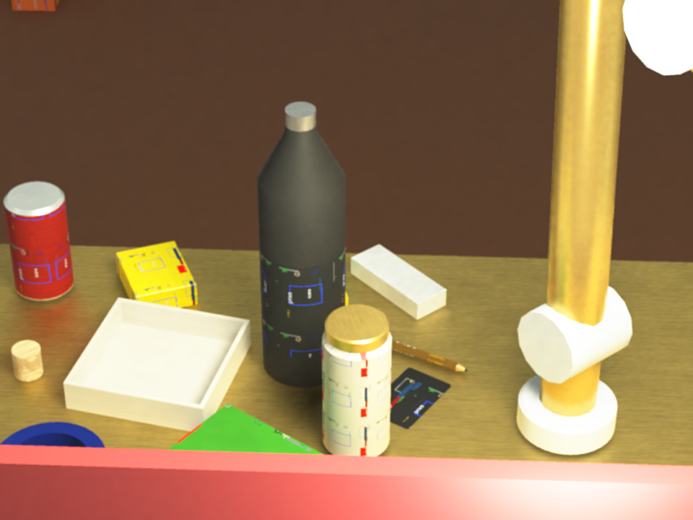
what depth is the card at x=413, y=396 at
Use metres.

1.76

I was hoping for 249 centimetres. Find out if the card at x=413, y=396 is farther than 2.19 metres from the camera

no

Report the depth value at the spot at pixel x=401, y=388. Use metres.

1.77

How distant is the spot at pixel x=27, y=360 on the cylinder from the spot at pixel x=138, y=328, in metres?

0.14

